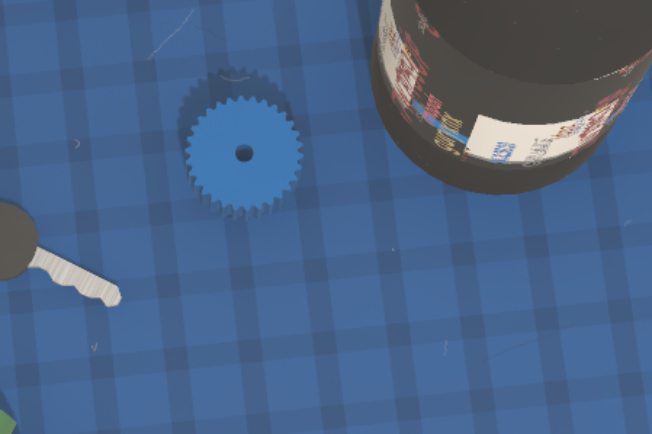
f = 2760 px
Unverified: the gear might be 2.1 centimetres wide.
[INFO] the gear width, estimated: 3.9 centimetres.
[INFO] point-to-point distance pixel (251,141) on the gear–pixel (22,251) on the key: 8.7 centimetres.
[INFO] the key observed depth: 94.6 centimetres.
